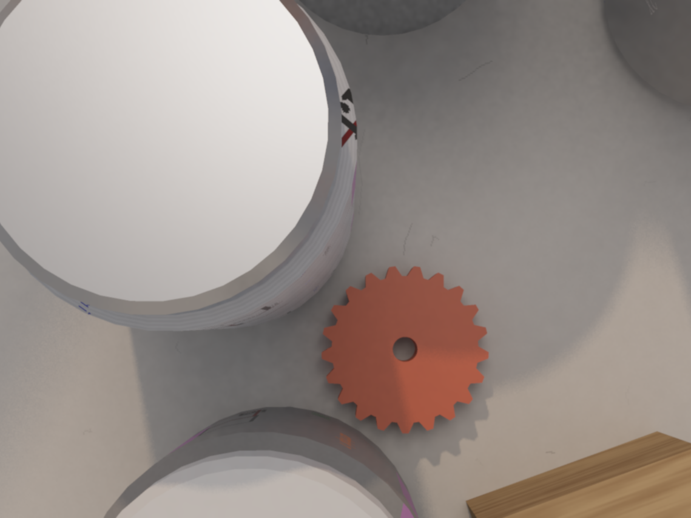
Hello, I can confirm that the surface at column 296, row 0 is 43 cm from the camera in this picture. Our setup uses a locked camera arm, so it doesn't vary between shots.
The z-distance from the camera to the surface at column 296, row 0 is 43 cm.
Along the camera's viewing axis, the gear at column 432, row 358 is 40.8 cm out.
